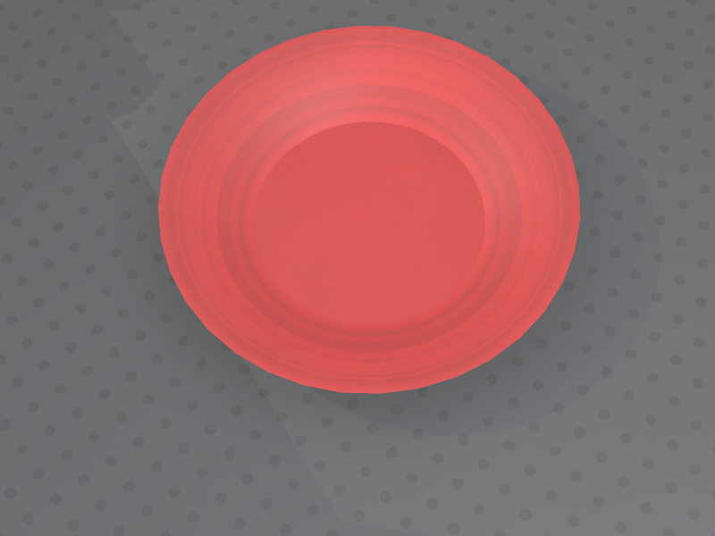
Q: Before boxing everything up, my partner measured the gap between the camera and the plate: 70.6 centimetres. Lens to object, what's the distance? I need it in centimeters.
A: 70.6 centimetres
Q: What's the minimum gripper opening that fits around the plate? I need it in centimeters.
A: 20.3 centimetres
